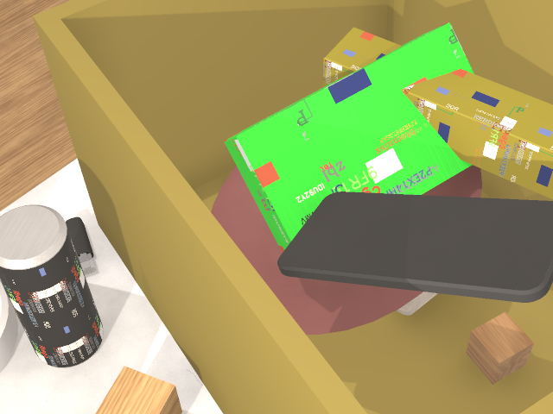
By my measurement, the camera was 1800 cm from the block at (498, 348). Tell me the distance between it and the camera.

That 1800 cm doesn't fit this picture. I'd estimate 62.4 cm.

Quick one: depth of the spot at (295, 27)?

Maybe 70.7 cm.

